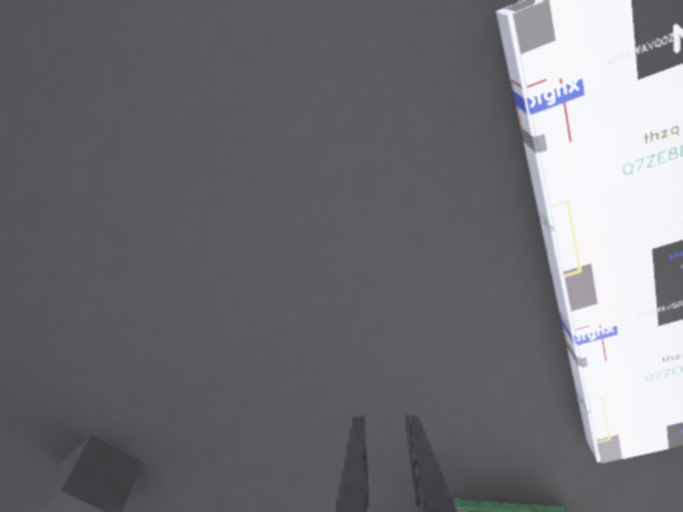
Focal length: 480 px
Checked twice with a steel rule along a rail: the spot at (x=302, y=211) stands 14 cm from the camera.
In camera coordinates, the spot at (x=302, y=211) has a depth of 14 cm.
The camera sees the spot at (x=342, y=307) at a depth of 16 cm.
